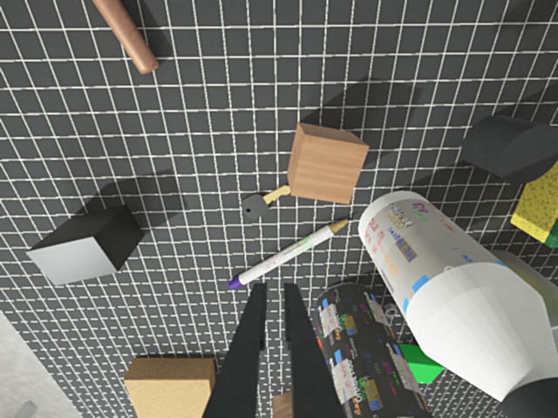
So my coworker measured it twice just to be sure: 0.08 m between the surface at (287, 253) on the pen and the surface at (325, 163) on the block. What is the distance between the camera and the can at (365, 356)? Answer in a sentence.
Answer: The depth is 0.153 m.
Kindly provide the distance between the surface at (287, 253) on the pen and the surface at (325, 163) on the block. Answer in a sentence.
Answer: I get 0.08 m.
